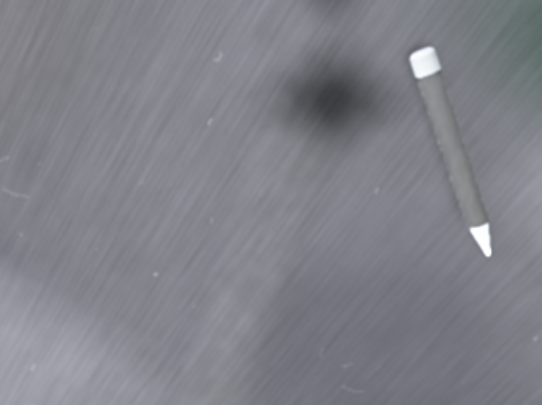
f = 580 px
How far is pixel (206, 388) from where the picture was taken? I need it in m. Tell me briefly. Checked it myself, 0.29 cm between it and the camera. 0.29 cm can't be right. It looks like about 0.29 m.
